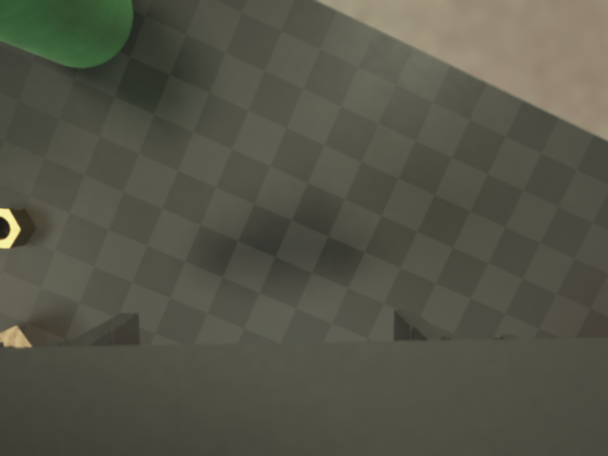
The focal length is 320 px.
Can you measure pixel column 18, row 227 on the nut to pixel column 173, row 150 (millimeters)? 84
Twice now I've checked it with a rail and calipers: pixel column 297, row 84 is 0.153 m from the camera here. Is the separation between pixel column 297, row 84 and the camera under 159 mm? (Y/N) Y
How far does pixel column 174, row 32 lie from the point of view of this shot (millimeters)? 150
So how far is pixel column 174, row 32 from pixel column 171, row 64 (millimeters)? 14
